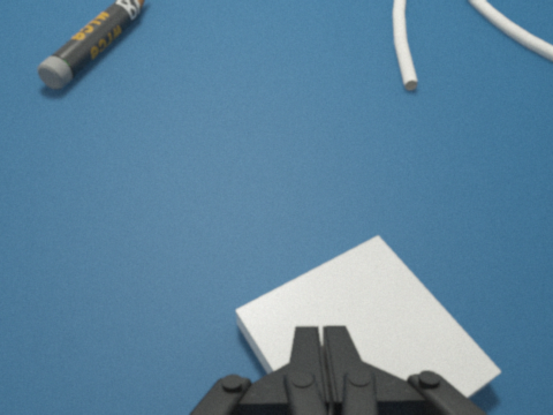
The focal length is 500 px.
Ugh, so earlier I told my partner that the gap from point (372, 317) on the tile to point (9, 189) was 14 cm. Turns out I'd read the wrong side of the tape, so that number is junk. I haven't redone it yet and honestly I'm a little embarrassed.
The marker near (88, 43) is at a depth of 23.8 cm.
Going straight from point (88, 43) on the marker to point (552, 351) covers 22.9 cm.
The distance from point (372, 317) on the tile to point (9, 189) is 14.3 cm.
